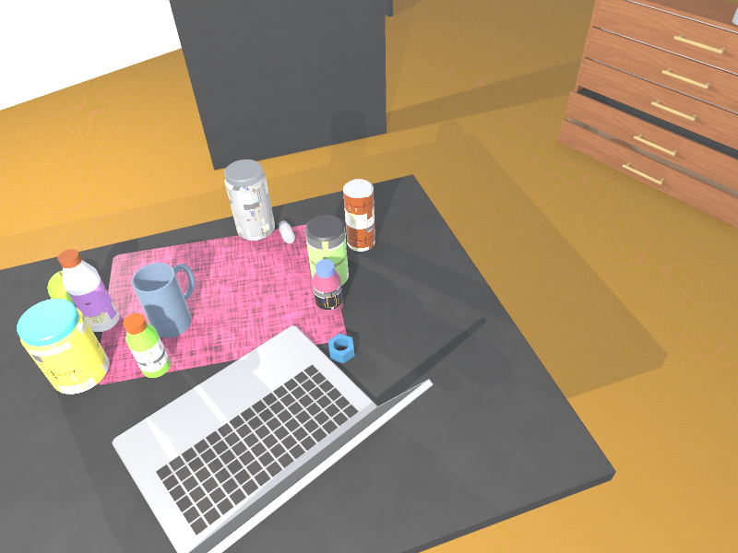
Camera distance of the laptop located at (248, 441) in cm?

80.8 cm.

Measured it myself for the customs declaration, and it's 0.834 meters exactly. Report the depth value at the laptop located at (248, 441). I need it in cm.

83.4 cm.

